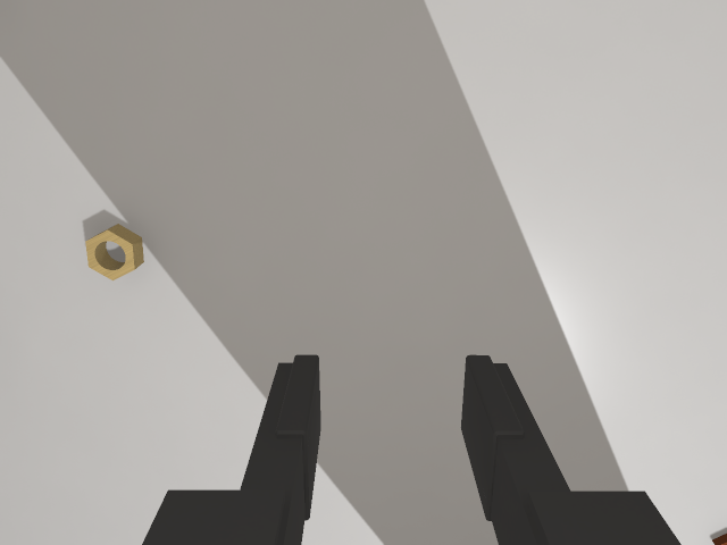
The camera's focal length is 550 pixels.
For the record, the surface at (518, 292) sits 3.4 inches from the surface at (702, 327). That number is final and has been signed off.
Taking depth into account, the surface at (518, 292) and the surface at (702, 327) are 3.4 inches apart.
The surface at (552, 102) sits 8.5 inches from the camera.
